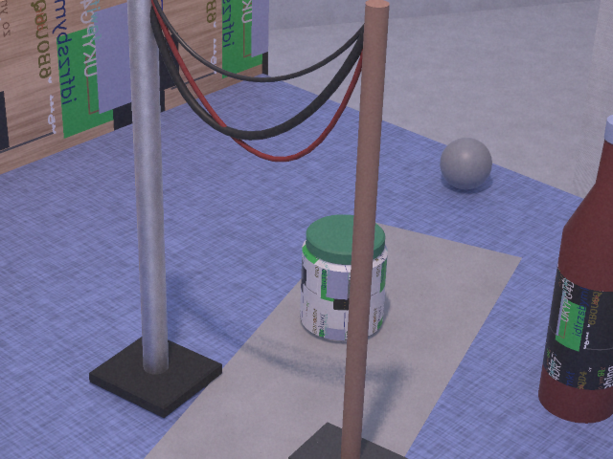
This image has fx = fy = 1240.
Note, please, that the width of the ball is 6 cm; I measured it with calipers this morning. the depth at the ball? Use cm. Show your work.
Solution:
Real size ≈ 6.0 cm (given)
Edges: (440, 163), (491, 163)
Size in the image = 491 − 440 = 51 px
Depth = focal length × real size ÷ size in the image = 1240 × 6.0 ÷ 51 = 145.9 cm
